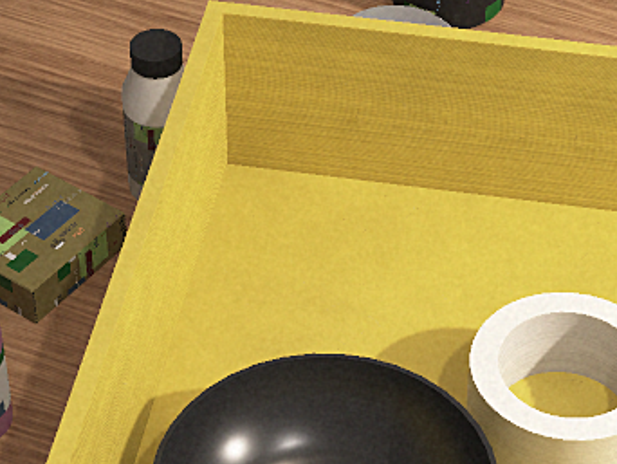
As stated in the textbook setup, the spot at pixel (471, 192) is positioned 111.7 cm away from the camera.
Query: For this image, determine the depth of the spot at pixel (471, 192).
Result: That's 111.7 cm.
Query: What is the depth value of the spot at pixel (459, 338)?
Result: It's 104.1 cm away.
